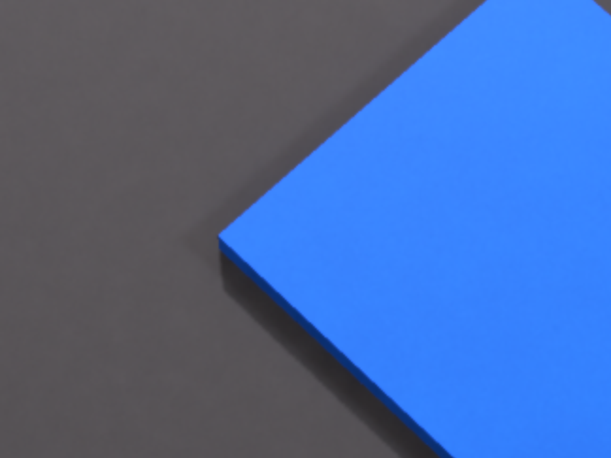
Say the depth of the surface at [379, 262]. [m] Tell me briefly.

0.474 m or so.

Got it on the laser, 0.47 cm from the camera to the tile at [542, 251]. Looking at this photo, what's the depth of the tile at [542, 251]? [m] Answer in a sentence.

About 0.474 m, going by the photo. Is 0.47 cm a typo?

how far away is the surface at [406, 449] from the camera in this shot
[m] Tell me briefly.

About 0.468 m from the camera.

